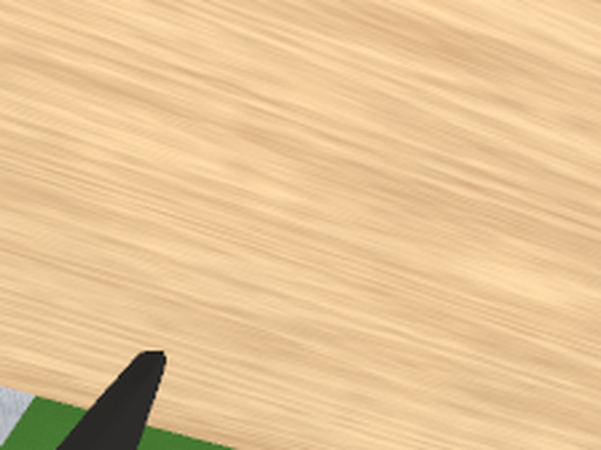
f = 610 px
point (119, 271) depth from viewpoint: 246 mm.
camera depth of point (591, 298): 219 mm.
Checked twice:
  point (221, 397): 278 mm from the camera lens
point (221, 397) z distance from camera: 278 mm.
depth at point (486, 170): 198 mm.
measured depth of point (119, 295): 254 mm.
